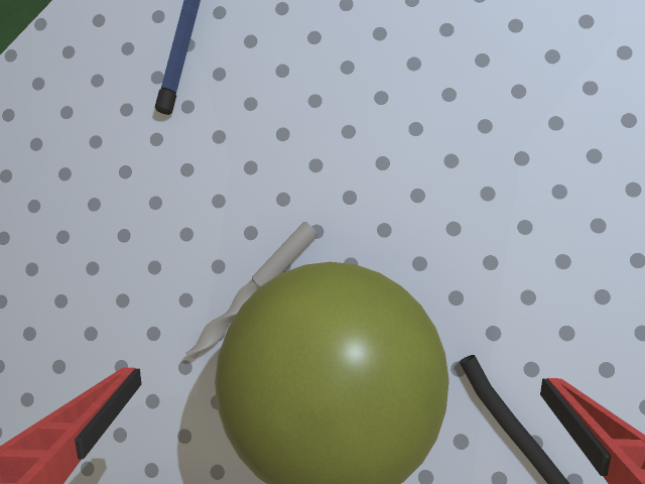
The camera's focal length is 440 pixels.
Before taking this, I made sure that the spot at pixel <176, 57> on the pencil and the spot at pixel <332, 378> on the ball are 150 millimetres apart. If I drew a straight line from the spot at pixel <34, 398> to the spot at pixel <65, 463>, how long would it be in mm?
135 millimetres

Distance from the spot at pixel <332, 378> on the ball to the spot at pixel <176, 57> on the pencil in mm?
150 millimetres

